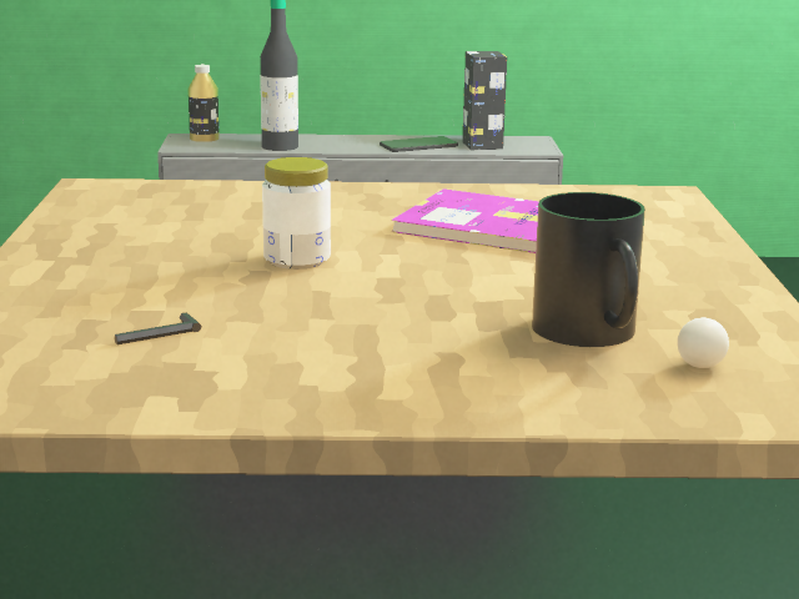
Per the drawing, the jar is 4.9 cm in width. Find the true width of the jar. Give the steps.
Real size: about 4.9 cm (your figure)
There's nothing to calculate: the width is 4.9 cm.
